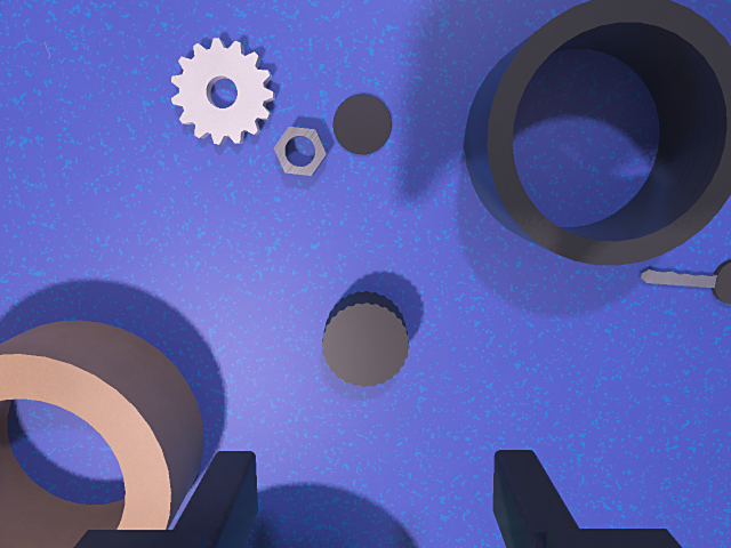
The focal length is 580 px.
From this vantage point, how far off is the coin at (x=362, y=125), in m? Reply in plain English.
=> The camera sees the coin at (x=362, y=125) at a depth of 0.25 m.
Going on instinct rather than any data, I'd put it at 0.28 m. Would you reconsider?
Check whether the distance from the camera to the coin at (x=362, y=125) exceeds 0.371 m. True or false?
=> False
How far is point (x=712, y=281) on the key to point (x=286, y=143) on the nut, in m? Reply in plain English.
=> Point (x=712, y=281) on the key and point (x=286, y=143) on the nut are 0.199 m apart.
